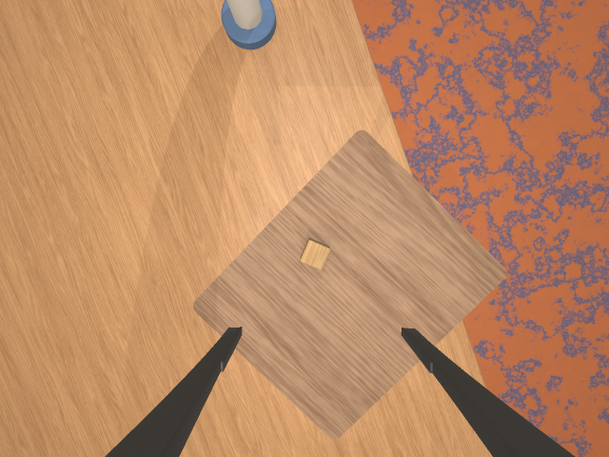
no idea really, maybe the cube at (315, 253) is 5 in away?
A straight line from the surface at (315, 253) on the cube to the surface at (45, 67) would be 23 in long.
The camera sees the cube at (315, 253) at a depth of 18 in.
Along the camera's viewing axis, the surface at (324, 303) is 20 in out.
